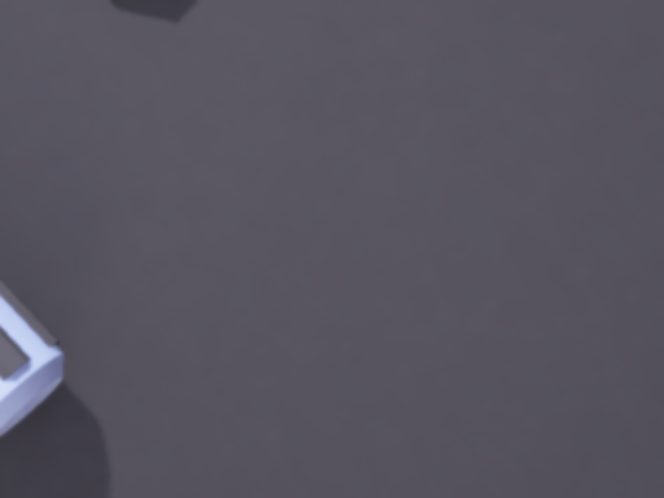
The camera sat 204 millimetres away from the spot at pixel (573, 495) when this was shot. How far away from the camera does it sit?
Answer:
204 millimetres.
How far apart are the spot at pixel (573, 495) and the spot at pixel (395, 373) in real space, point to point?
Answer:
48 millimetres.
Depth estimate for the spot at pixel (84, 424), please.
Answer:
186 millimetres.
